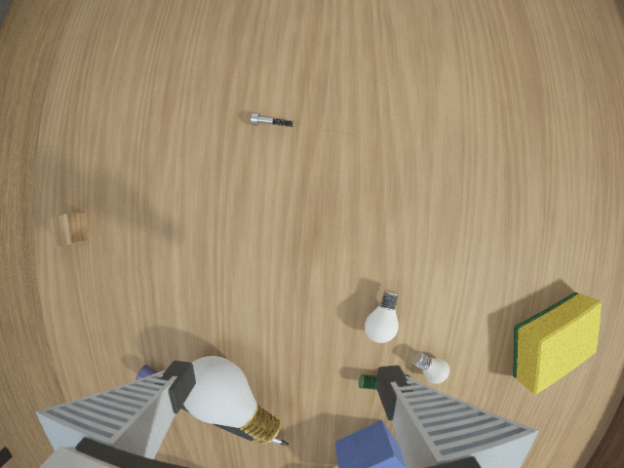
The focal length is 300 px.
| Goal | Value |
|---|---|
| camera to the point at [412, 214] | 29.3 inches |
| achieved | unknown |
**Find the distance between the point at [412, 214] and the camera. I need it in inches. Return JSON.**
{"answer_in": 8.3}

